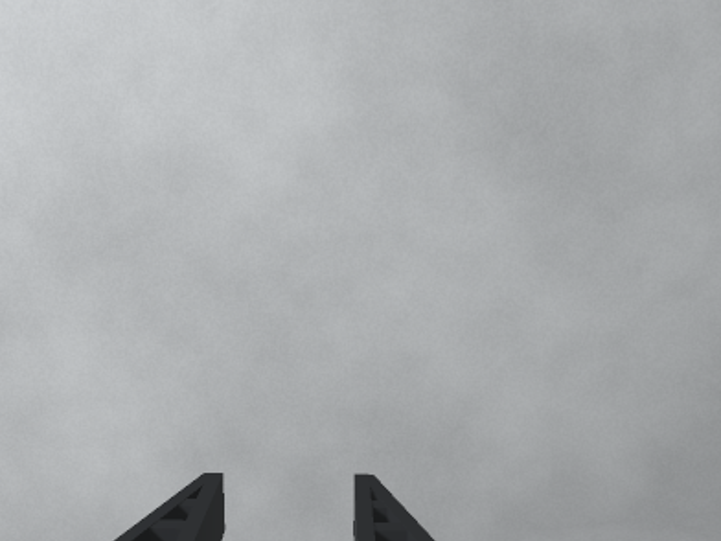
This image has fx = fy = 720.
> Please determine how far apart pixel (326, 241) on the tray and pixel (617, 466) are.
about 10.4 cm
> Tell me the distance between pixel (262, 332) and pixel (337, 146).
about 5.3 cm
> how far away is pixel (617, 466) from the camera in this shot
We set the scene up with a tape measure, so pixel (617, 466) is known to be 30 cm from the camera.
30 cm
